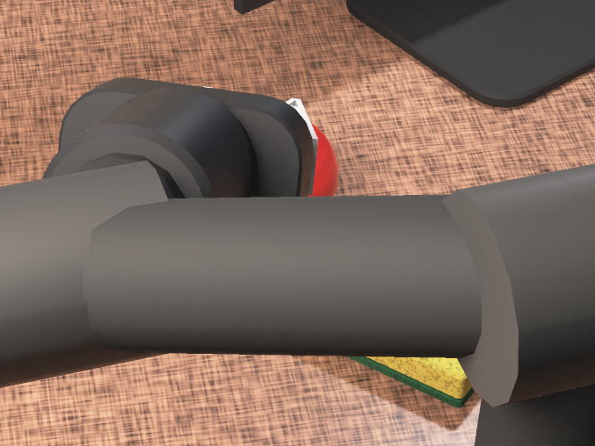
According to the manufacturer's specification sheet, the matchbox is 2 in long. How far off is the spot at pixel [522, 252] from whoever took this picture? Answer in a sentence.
In camera coordinates, the spot at pixel [522, 252] has a depth of 17.8 in.
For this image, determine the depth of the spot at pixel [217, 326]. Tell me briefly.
The depth of the spot at pixel [217, 326] is 19.7 in.
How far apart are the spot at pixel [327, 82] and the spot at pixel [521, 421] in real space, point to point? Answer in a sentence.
The 3D distance between the spot at pixel [327, 82] and the spot at pixel [521, 421] comes to 29.5 in.
